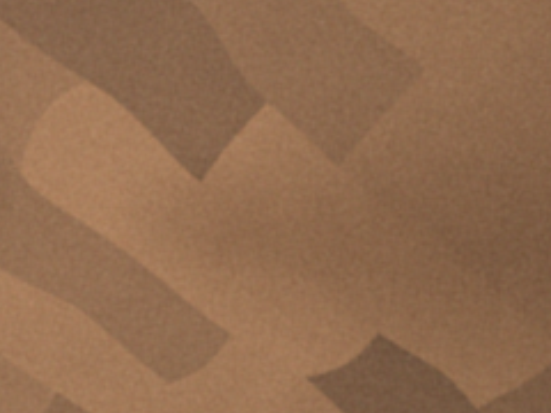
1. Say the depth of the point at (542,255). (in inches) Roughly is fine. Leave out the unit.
5
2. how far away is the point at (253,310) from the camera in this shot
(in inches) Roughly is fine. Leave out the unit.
5
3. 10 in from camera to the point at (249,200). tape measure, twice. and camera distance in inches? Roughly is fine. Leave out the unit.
10
